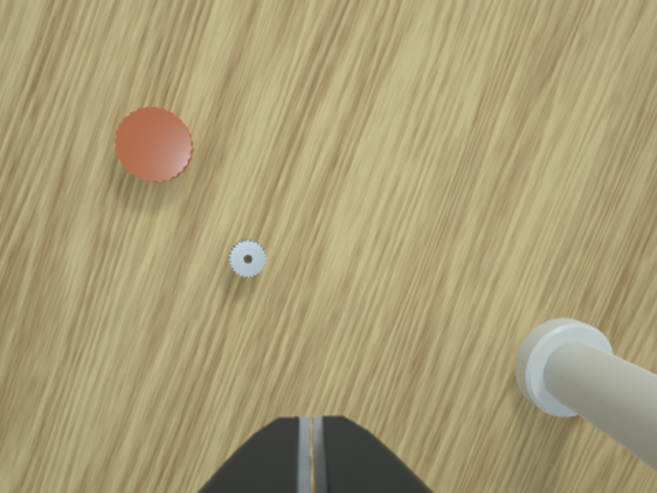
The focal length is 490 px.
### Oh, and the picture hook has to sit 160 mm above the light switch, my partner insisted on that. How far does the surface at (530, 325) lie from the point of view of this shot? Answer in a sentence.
I'd estimate 461 mm.

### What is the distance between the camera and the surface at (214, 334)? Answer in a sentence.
Its depth is about 405 mm.

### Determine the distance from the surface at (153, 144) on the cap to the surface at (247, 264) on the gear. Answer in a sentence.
The distance is about 115 mm.

